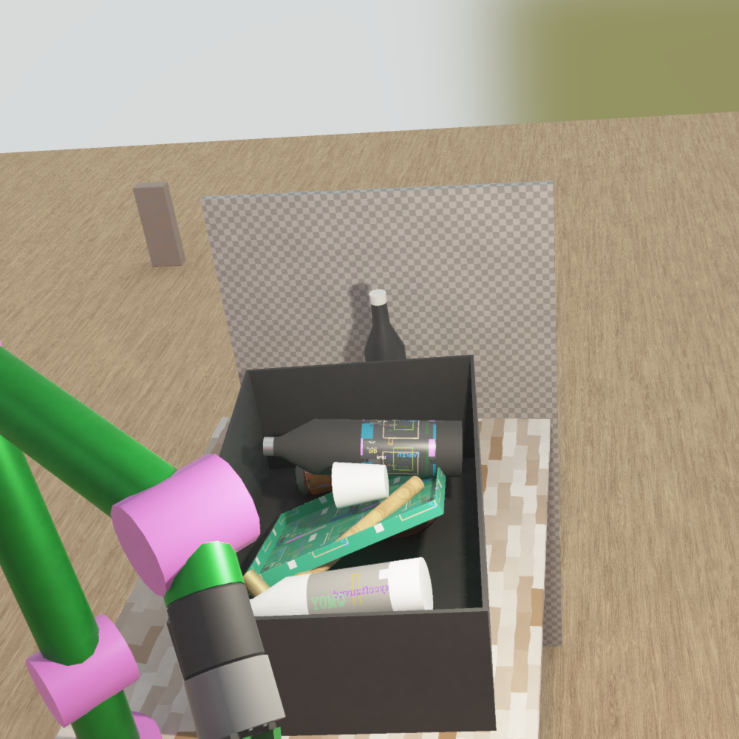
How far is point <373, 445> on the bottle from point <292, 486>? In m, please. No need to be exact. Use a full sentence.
In the real scene, point <373, 445> on the bottle and point <292, 486> are separated by 0.3 m, point to point.
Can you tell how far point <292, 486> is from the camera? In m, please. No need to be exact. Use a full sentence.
In camera coordinates, point <292, 486> has a depth of 1.8 m.
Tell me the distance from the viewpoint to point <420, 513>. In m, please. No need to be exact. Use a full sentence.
Measured from the camera, point <420, 513> is 1.4 m away.
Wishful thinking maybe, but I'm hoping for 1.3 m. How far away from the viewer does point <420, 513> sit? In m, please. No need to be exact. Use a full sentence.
The distance between the lens and point <420, 513> is 1.4 m.
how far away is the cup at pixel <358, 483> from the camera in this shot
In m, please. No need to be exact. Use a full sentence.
Relative to the camera, the cup at pixel <358, 483> sits at a depth of 1.5 m.
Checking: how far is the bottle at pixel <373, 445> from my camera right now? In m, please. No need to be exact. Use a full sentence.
The bottle at pixel <373, 445> sits 1.5 m from the camera.
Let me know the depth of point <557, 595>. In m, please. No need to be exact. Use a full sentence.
The z-distance from the camera to point <557, 595> is 2.3 m.
